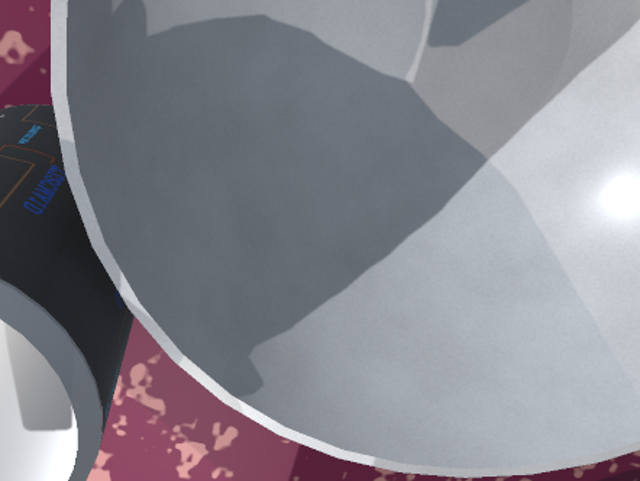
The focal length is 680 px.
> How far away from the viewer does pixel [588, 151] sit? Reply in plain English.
I'd estimate 22.4 centimeters.
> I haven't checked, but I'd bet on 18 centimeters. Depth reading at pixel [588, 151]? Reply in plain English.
Close to 22.4 centimeters.
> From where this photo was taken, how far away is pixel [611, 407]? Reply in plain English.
Looks like 19.3 centimeters.
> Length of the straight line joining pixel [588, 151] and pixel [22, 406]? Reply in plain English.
roughly 18.2 centimeters
